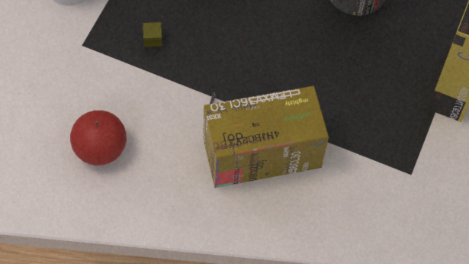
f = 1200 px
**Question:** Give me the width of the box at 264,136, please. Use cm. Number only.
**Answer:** 13

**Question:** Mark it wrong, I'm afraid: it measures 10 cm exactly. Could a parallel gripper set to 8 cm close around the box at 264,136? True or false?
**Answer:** False.

